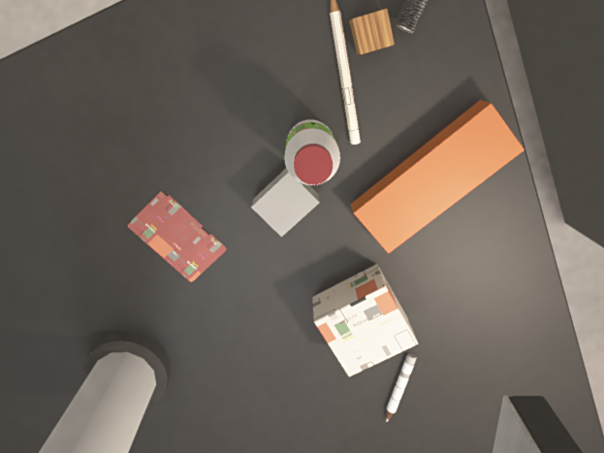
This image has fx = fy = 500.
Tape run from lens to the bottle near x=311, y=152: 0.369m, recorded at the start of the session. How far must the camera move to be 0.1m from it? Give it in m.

0.269

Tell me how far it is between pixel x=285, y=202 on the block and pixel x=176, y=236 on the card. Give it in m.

0.119

